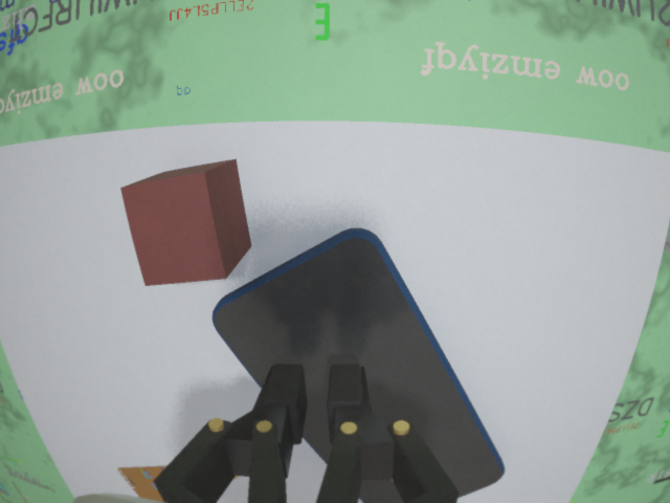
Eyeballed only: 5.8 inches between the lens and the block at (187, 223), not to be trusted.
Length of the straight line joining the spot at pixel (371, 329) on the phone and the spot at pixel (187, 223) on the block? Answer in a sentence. I'd say 3.2 inches.
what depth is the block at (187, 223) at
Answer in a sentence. That's 4.9 inches.
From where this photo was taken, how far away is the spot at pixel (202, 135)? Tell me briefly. Approximately 5.9 inches.
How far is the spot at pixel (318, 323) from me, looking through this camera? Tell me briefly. 6.4 inches or so.
